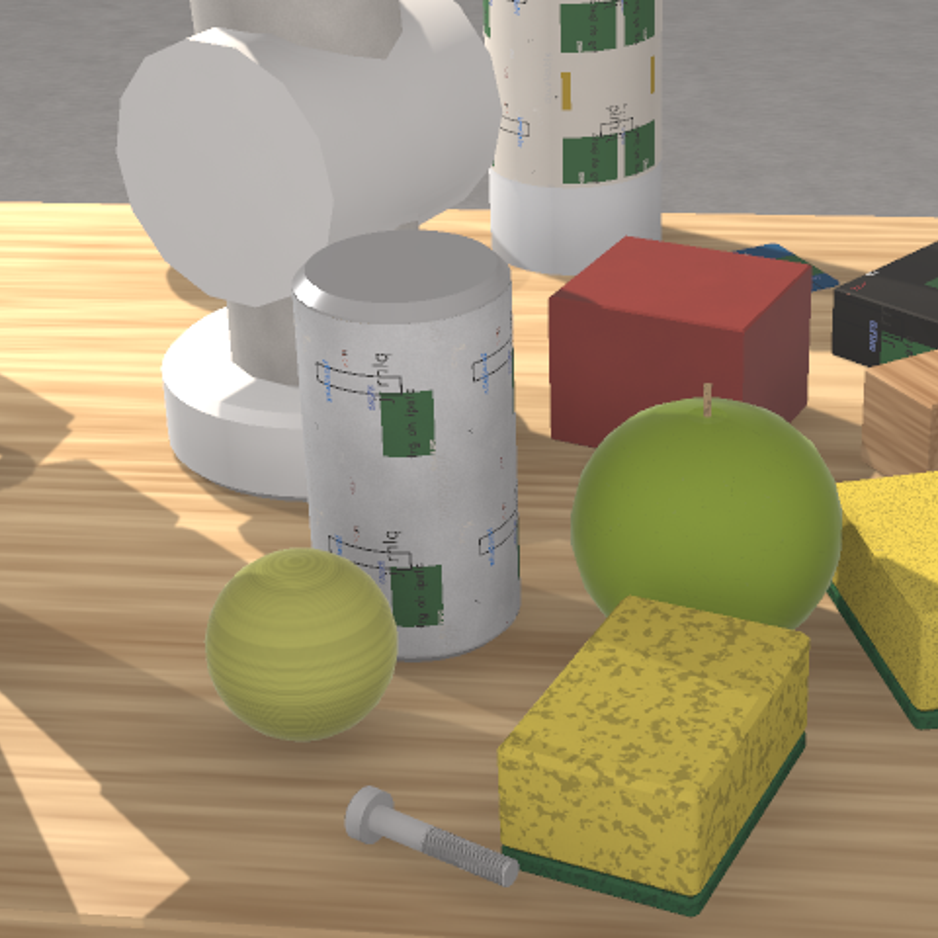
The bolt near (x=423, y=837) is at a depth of 617 mm.
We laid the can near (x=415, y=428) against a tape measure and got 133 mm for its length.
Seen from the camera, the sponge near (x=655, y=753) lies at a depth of 598 mm.
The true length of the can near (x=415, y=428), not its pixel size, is 133 mm.
